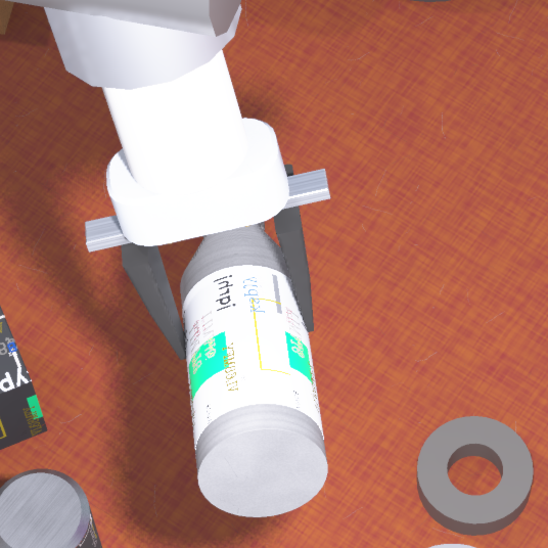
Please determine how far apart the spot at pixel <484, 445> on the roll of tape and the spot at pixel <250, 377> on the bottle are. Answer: The straight-line distance between the spot at pixel <484, 445> on the roll of tape and the spot at pixel <250, 377> on the bottle is 37 cm.
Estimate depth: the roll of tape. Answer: The distance from the camera to the roll of tape is 134.4 cm.
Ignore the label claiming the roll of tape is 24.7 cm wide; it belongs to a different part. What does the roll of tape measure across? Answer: The span of the roll of tape from edge to edge is 6.5 cm.
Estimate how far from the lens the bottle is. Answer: The distance from the camera to the bottle is 100.4 cm.
